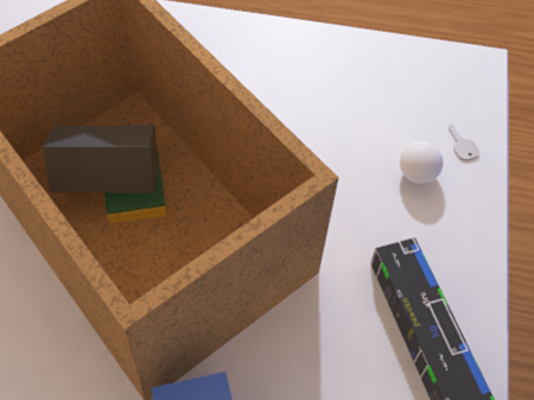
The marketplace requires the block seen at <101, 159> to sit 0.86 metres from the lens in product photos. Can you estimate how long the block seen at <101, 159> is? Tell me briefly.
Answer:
I'd put the block seen at <101, 159> at 0.106 metres.
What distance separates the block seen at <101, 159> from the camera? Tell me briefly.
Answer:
Estimated at 0.729 metres.
